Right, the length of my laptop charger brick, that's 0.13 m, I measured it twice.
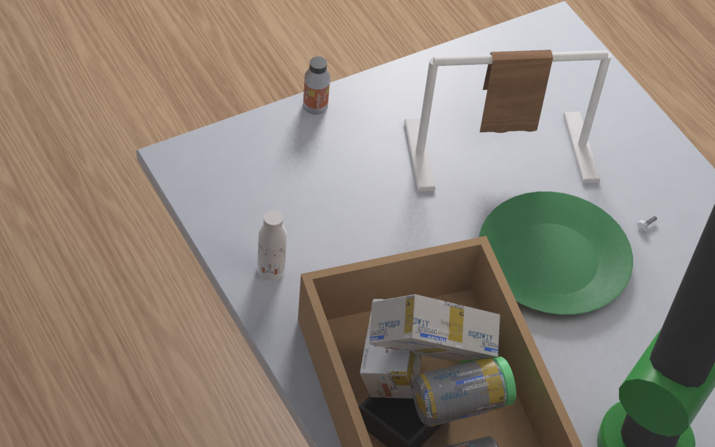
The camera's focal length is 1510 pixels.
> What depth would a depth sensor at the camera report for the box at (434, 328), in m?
2.11 m
